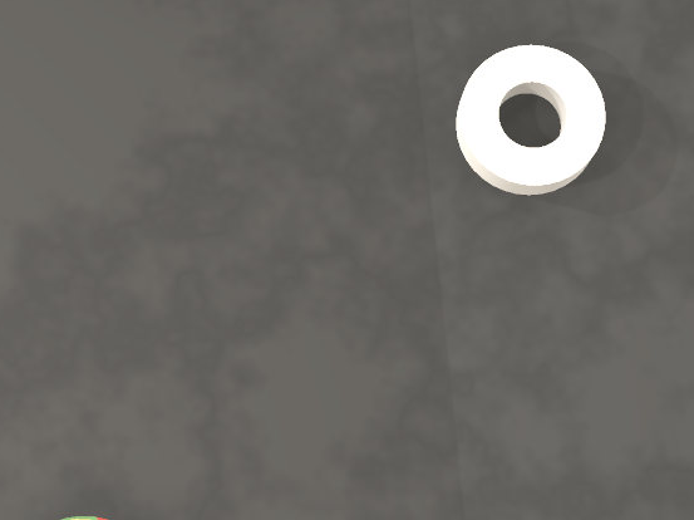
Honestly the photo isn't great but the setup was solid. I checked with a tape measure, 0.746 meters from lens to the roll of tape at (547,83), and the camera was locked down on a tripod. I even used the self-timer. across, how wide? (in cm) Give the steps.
Depth ~ 74.6 cm (from the question)
Edges: (466, 88), (595, 152)
Size in pixels = sqrt((595 - 466)**2 + (152 - 88)**2) = 144 px
Focal length ~ 2020 px
Real size = depth * size in pixels / focal length = 74.6 * 144 / 2020 = 5.3 cm
